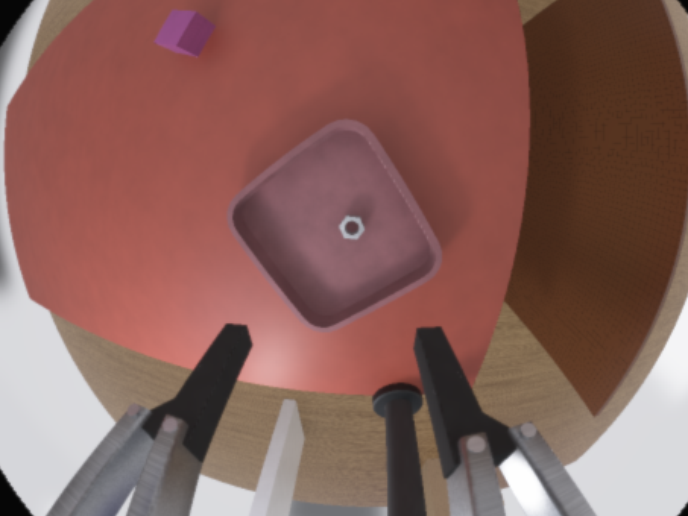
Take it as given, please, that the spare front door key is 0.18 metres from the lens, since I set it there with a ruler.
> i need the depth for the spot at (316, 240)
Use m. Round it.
I'd say 0.31 metres.
